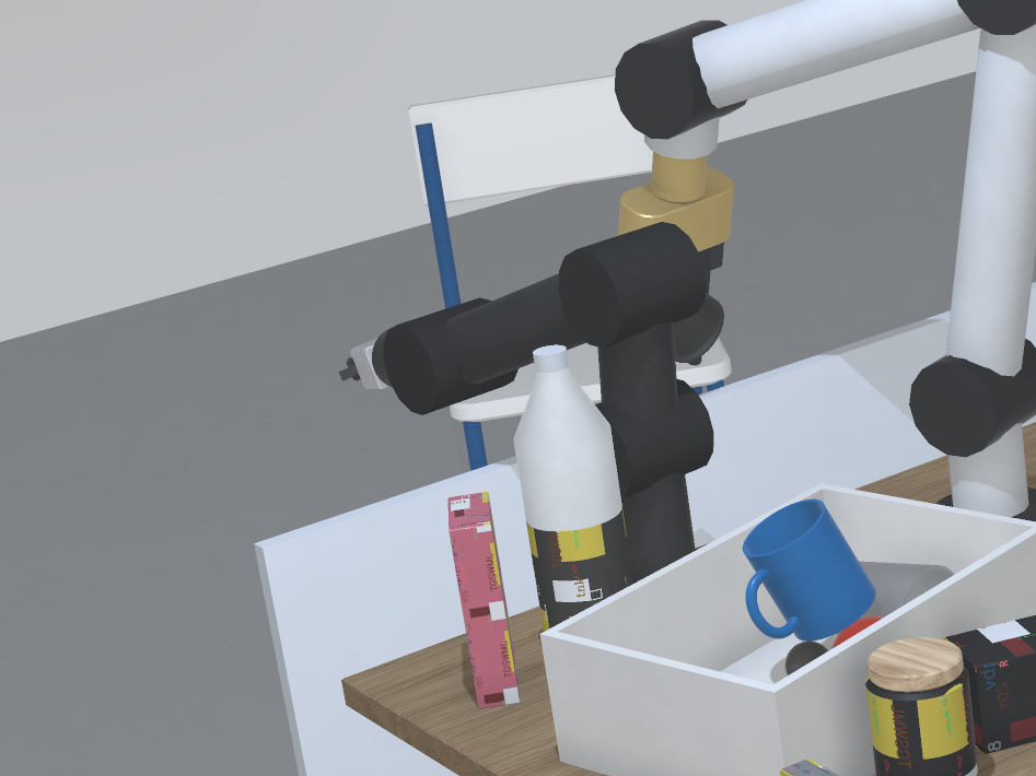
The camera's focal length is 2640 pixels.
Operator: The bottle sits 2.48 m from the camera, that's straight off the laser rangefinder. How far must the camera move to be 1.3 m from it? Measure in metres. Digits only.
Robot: 1.18
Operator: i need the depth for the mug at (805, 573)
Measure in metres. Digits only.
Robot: 2.38
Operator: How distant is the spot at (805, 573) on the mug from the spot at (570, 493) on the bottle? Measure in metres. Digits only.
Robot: 0.25
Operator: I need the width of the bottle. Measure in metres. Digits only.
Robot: 0.09
